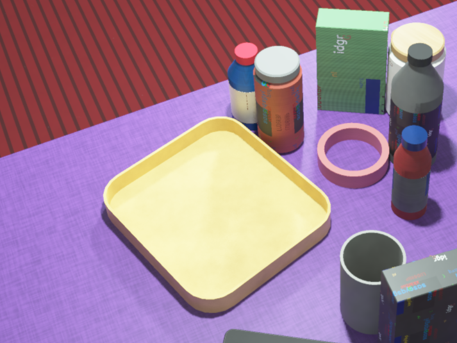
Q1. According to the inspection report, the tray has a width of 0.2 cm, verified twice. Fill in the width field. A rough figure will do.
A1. About 0.2m, going by the photo. Is 0.2 cm a typo?

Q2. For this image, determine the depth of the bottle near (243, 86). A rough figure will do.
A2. 1.3m.

